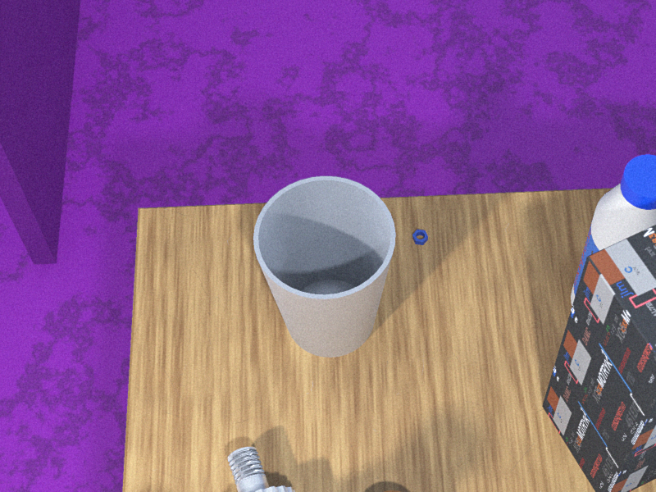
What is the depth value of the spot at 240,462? ~0.776 m
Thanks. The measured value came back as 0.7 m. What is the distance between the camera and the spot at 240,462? 0.7 m
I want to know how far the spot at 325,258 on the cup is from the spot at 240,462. ~0.14 m
